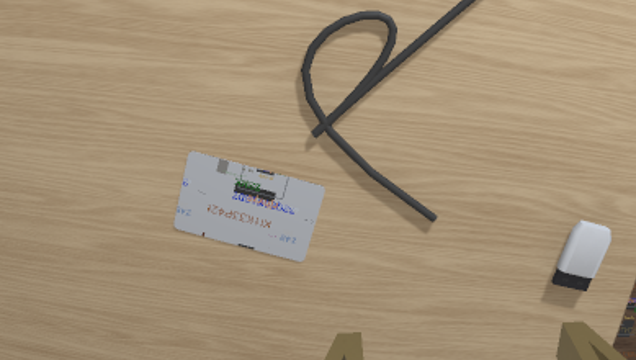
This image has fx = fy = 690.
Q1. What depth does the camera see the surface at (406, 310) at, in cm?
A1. 44.8 cm

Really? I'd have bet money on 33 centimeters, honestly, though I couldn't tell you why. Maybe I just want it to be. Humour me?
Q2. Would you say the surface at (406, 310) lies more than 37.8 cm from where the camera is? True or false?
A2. true

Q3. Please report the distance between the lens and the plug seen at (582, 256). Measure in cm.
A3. 41.9 cm

